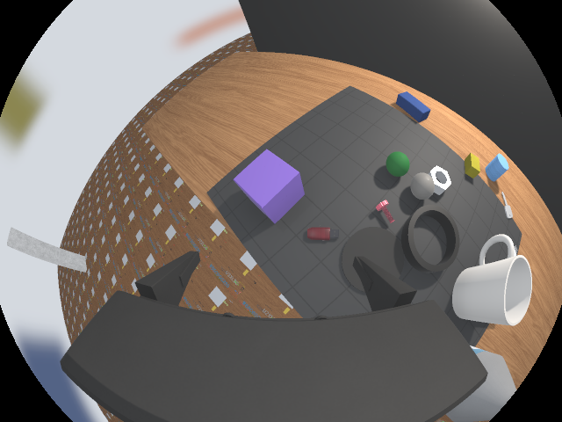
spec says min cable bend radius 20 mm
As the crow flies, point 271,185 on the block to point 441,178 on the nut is 278 mm.
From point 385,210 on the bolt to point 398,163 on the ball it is 71 mm.
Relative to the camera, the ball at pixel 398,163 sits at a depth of 220 mm.
